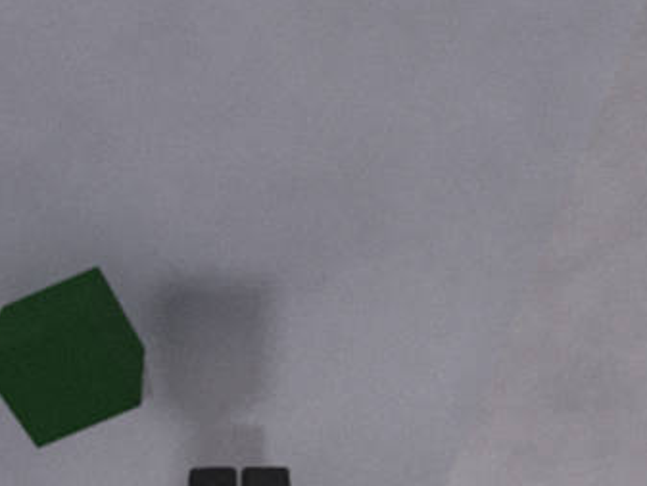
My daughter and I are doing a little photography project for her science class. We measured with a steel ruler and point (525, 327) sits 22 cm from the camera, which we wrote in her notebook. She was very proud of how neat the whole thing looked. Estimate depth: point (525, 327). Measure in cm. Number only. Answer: 22
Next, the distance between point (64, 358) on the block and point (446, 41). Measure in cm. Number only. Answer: 12.3
